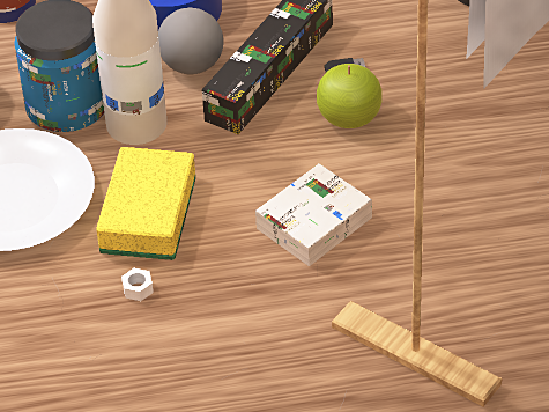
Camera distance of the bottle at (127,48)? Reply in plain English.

The bottle at (127,48) has a depth from the camera of 1.91 m.

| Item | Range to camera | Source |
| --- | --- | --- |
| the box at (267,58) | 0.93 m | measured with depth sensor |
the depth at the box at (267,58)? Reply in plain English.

The z-distance from the camera to the box at (267,58) is 0.93 m.

